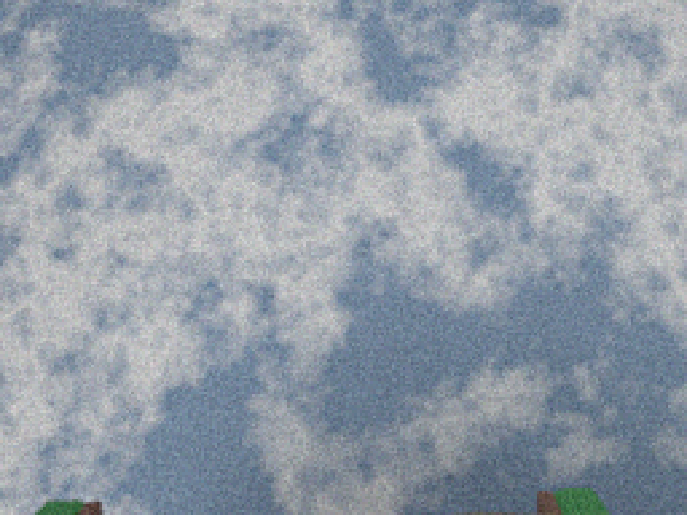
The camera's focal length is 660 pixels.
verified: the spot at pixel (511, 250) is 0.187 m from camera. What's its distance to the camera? 0.187 m
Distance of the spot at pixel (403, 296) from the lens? roughly 0.187 m
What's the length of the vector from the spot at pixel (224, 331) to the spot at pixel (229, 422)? roughly 0.026 m
